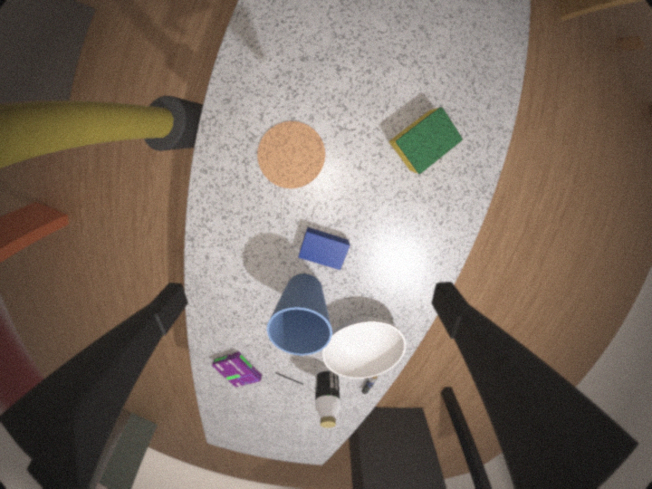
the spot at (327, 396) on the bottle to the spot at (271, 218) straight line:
351mm
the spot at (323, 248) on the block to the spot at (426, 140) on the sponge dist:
213mm
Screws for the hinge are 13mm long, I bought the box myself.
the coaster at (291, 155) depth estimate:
339mm
